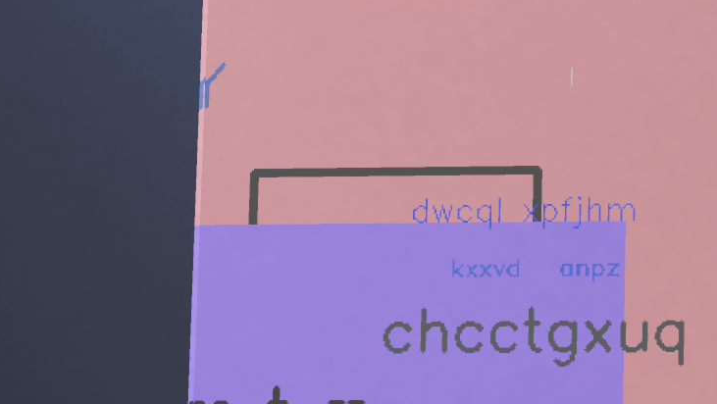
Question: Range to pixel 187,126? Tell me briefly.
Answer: It's roughly 60.6cm from the lens.

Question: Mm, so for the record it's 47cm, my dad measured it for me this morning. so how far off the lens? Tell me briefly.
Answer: The depth is 47cm.

